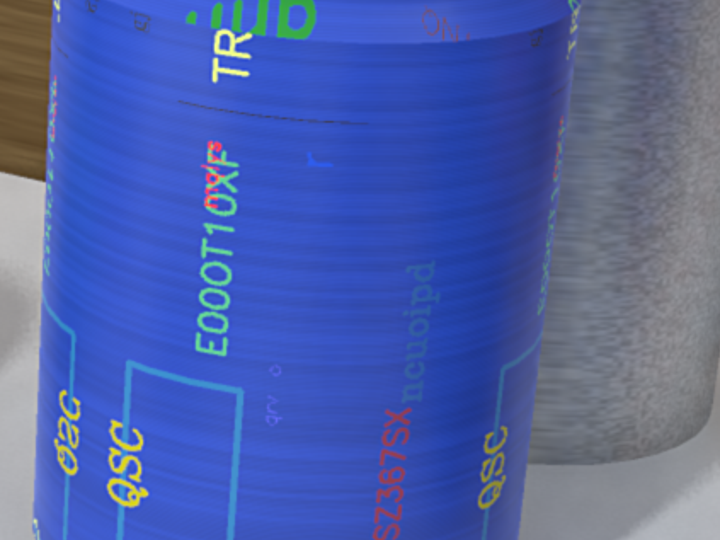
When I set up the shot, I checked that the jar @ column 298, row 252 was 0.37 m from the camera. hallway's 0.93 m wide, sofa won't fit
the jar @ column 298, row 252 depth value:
0.37 m
